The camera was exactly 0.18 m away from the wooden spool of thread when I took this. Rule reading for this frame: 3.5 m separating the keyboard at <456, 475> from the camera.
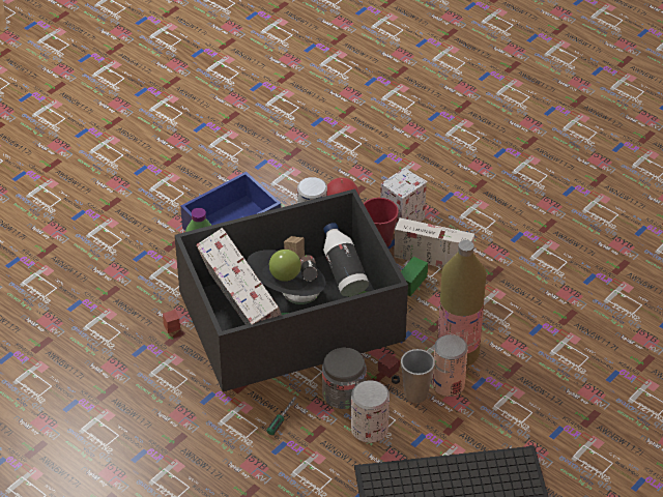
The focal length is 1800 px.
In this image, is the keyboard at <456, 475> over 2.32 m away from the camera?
Yes.
